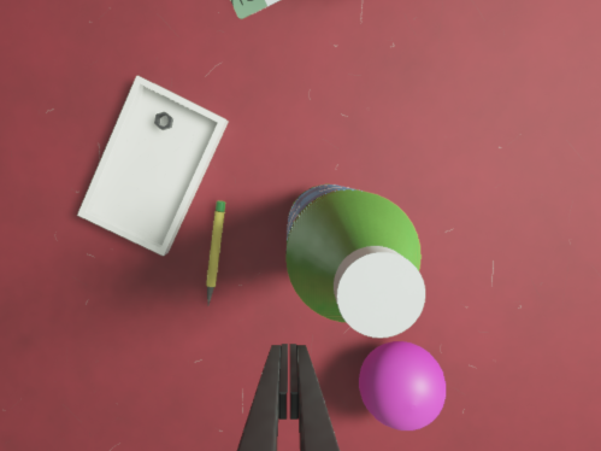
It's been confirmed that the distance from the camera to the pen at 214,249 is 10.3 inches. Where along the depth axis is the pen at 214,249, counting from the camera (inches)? 10.3 inches.
